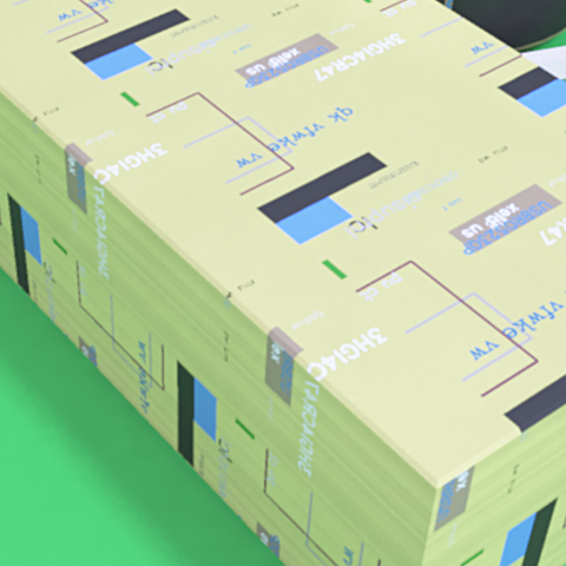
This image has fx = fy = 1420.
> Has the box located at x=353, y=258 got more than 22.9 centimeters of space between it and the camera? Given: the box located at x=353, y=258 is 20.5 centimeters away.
No.
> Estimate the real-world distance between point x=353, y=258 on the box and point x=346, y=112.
3.5 centimeters.
